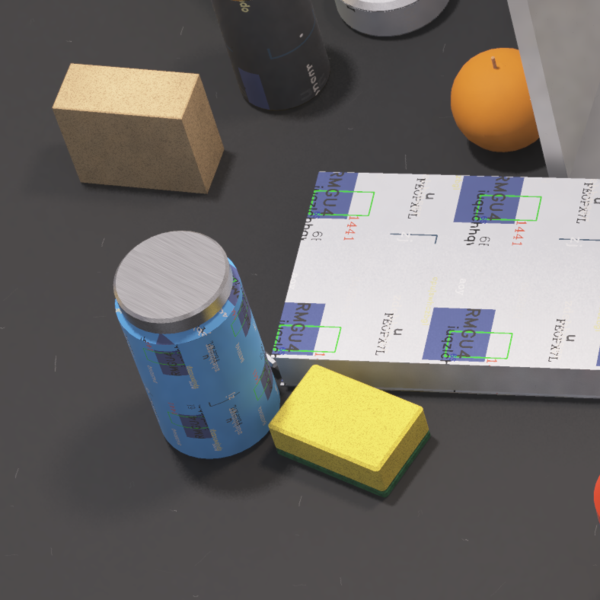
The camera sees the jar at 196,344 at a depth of 2.4 m.
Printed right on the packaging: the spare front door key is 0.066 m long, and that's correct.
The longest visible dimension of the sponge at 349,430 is 0.1 m.
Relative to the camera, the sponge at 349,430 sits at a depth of 2.4 m.
